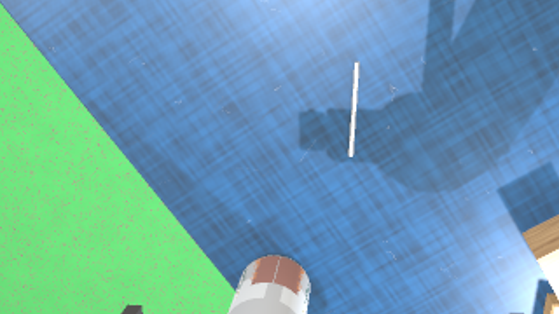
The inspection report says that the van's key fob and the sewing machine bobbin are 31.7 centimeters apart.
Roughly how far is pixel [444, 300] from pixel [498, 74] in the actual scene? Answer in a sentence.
They're about 18.1 centimeters apart.
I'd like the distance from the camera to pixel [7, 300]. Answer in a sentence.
It's about 162.6 centimeters away.
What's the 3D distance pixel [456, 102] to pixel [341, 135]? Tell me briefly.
8.3 centimeters or so.
